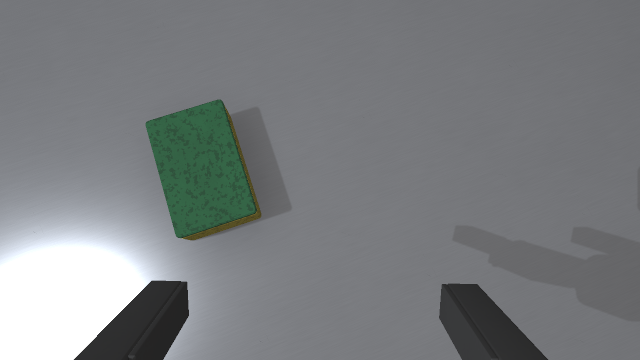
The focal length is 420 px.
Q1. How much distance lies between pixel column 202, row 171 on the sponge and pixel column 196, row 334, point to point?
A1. 135 mm

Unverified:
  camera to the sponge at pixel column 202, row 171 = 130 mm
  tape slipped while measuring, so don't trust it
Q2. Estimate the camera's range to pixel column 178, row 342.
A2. 342 mm

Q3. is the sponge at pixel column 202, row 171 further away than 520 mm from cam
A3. no

